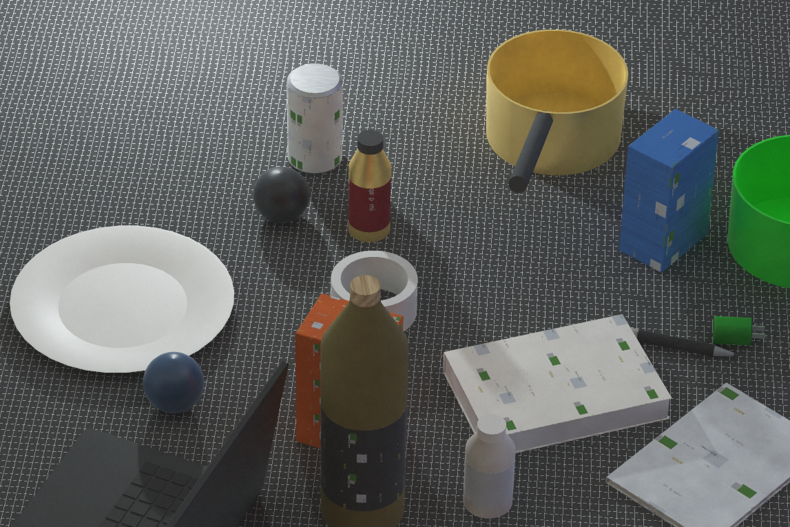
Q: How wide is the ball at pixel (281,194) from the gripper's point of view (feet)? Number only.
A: 0.2
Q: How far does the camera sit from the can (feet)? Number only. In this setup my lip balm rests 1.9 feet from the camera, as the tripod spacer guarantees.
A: 11.2
